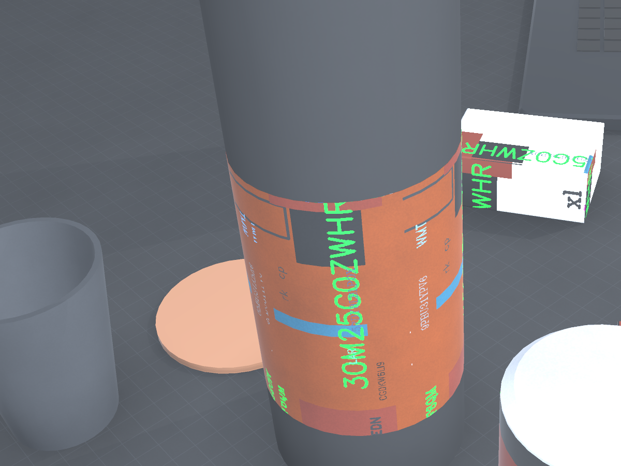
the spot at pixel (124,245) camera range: 59.3cm
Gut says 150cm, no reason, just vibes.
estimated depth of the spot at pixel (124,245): 59.3cm
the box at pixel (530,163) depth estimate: 55.7cm
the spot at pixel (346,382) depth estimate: 38.2cm
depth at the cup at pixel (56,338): 41.8cm
